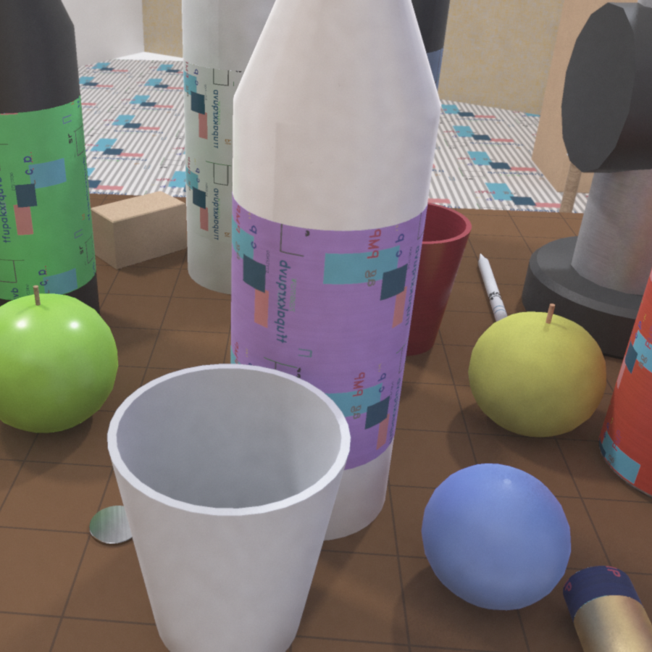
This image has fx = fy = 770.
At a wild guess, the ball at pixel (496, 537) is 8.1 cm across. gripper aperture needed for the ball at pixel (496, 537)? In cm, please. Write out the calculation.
Distance ≈ 29.8 cm
Edge pixels: (422, 536), (569, 536)
Size in pixels = 569 - 422 = 147 px
Physical size = distance · size in pixels / focal length = 29.8 · 147 / 770 = 5.7 cm
